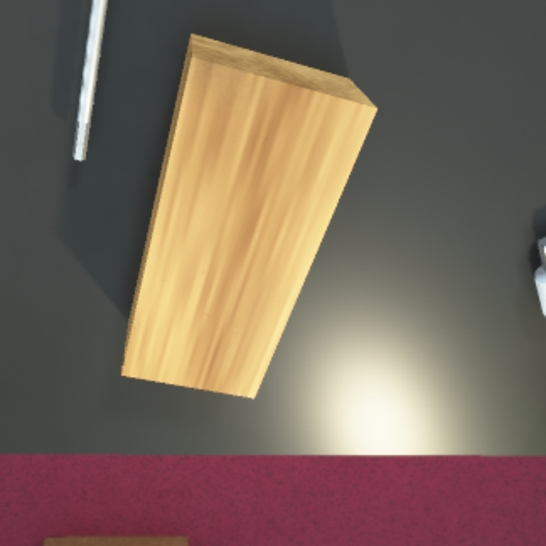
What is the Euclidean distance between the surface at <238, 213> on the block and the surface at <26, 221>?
Roughly 6.8 cm in a straight line.

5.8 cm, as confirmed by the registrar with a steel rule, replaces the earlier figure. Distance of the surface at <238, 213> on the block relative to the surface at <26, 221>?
It's 5.8 cm, as stated.

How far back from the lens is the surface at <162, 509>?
The depth is 125.3 cm.

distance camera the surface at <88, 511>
That's 122.8 cm.

